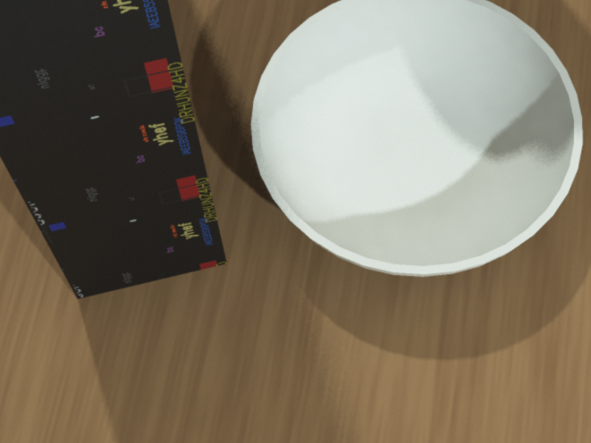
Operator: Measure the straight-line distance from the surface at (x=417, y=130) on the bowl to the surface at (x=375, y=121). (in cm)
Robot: ~1.7 cm
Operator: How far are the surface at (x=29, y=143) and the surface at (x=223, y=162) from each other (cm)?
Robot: ~13.3 cm
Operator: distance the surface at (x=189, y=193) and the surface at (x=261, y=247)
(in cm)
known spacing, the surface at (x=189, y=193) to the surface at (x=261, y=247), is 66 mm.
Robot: 6.6 cm
